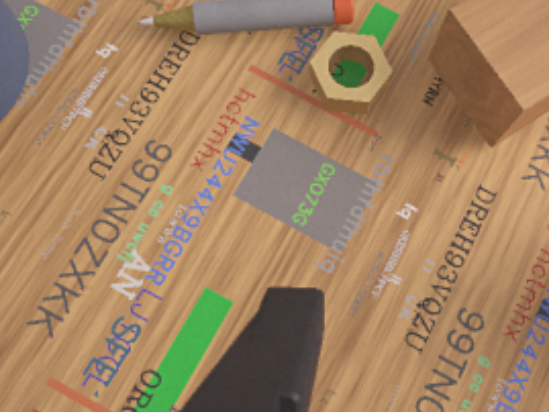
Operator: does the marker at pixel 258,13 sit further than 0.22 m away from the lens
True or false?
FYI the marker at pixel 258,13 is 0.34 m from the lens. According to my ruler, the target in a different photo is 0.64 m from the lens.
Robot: true
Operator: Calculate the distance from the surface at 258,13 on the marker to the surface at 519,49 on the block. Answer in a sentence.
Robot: I get 0.12 m.
